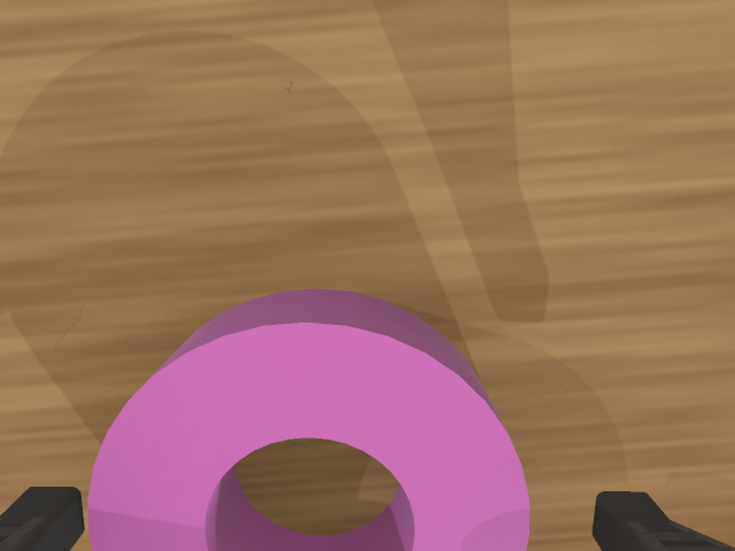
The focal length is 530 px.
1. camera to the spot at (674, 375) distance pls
0.096 metres
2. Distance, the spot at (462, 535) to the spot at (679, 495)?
0.05 metres
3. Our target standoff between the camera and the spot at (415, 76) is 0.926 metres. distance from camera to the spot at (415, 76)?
0.084 metres
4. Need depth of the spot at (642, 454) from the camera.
0.099 metres
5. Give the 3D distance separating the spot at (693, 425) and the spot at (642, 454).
0.011 metres
